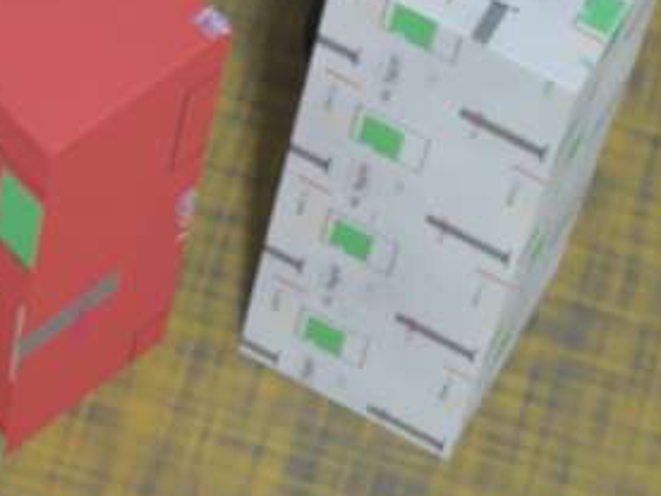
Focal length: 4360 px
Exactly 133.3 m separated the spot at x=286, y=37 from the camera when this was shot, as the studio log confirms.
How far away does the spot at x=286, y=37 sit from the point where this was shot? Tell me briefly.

About 133.3 cm, going by the photo. Is 133.3 m a typo?

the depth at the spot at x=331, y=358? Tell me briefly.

Maybe 125.3 cm.

